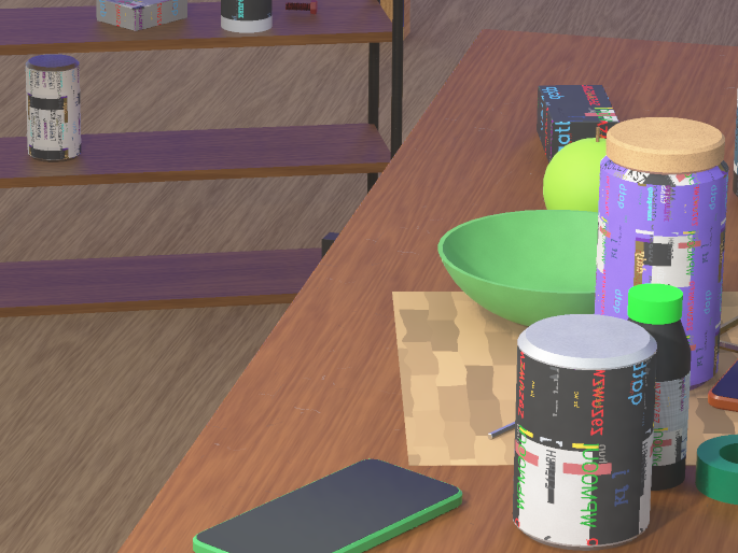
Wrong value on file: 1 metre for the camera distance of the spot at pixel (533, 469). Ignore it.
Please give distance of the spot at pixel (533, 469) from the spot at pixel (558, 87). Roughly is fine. Straight-line distance, the spot at pixel (533, 469) to the spot at pixel (558, 87): 0.7 metres.
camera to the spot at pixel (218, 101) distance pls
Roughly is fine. The spot at pixel (218, 101) has a depth from the camera of 4.8 metres.
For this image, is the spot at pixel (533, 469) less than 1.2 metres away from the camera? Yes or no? no
